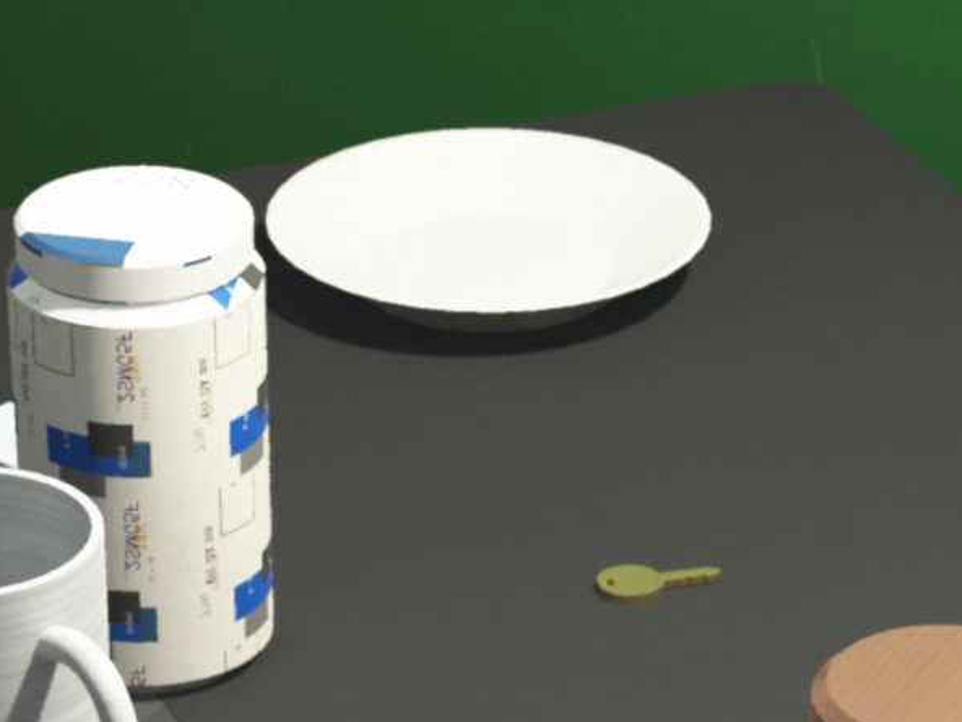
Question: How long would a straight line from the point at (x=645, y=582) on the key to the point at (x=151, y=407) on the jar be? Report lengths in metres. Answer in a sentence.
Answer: The point at (x=645, y=582) on the key and the point at (x=151, y=407) on the jar are 0.19 m apart.

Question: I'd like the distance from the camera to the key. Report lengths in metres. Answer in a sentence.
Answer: The range from the camera to the key is 1.7 m.

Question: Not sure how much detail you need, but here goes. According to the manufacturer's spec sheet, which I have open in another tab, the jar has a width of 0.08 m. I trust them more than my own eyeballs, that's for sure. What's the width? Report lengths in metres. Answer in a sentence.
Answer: The jar has a width of 0.08 m.

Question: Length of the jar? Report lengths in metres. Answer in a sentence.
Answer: The longest visible dimension of the jar is 0.17 m.

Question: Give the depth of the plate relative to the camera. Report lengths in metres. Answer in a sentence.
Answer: The plate is at a depth of 2.04 m.

